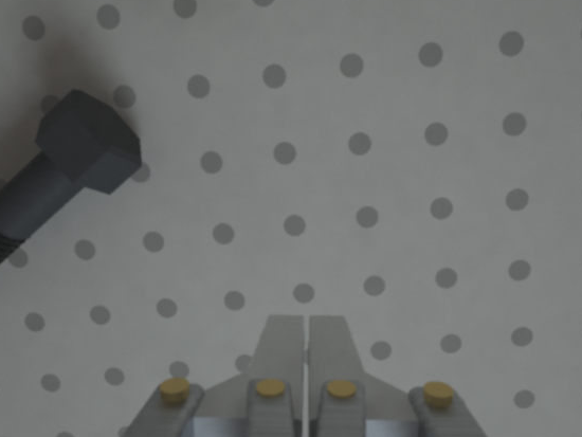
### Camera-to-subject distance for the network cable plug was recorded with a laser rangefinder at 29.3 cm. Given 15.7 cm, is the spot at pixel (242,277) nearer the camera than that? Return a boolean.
false

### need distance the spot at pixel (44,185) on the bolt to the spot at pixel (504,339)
It's about 18.9 cm.

